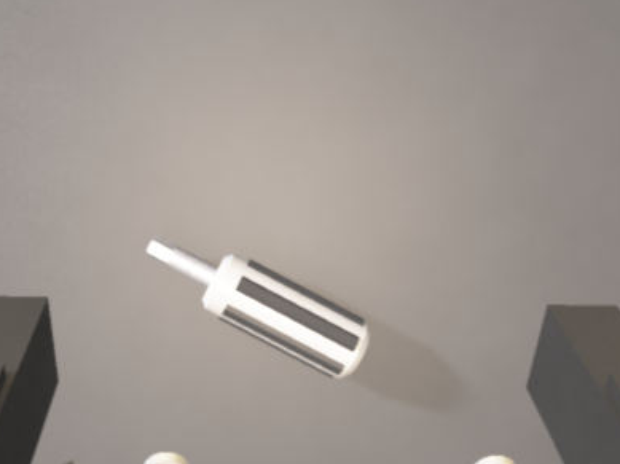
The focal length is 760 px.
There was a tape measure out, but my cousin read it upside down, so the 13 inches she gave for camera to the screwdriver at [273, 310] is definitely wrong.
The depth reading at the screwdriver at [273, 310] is 12 inches.
